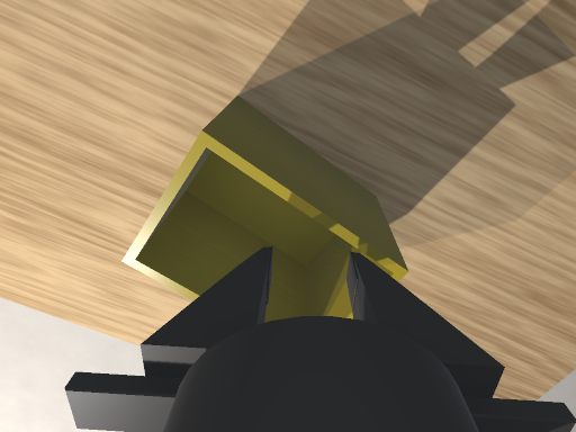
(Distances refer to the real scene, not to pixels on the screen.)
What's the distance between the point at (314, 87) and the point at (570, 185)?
approx. 7.3in

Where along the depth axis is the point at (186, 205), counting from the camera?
approx. 9.5in

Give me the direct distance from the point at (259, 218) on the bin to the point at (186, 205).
approx. 2.1in

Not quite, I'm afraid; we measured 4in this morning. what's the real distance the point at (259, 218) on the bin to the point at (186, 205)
4in

